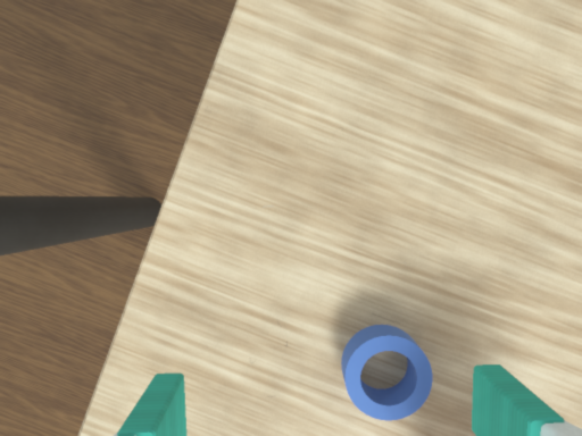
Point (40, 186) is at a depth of 1.139 meters.
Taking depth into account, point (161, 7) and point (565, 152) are 1.177 meters apart.
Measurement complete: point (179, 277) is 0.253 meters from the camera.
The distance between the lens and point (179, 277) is 0.253 meters.
